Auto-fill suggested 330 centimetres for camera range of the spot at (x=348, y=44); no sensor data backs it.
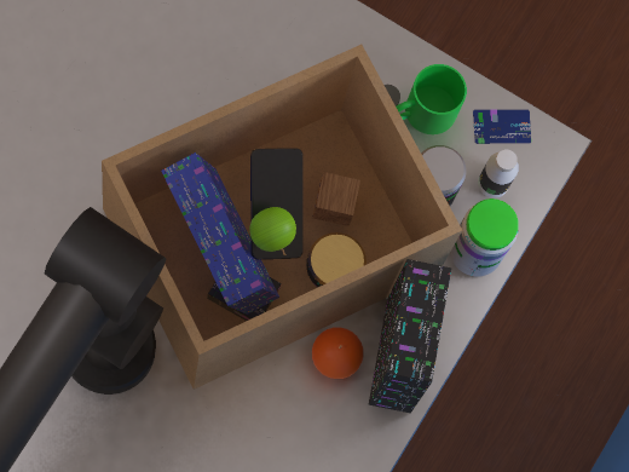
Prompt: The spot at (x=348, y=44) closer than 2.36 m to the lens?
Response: no

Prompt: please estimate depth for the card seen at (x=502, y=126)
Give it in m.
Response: That's 3.07 m.

